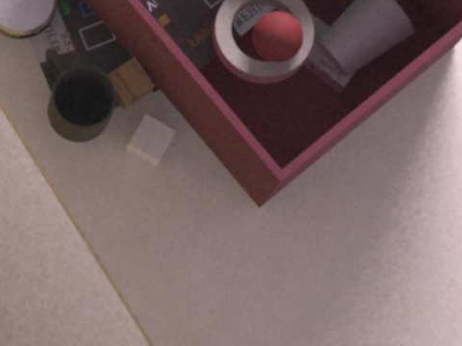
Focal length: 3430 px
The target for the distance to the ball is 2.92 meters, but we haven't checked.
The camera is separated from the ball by 3.78 meters.
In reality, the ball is 0.05 meters wide.
